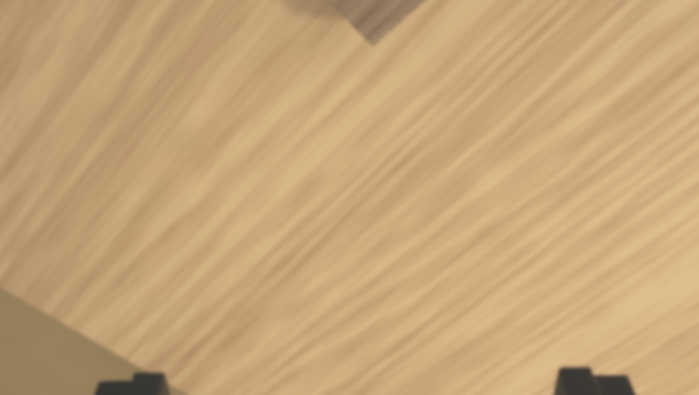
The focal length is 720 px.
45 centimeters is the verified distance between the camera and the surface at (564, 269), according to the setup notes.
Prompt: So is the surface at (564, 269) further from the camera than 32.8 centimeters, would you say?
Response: yes

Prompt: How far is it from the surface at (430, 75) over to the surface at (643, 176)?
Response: roughly 13.6 centimeters

